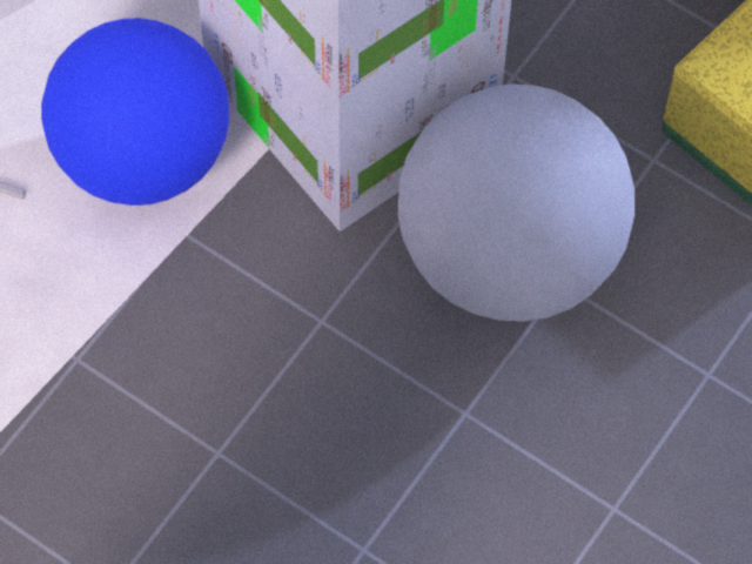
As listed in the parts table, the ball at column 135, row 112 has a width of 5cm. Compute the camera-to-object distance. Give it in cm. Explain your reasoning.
True span = 5.0 cm (from the question)
Edge pixels: (41, 111), (228, 111)
Apparent span = 228 - 41 = 187 px
Focal length ~ 2570 px
Depth = focal length * true span / apparent span = 2570 * 5.0 / 187 = 68.7 cm
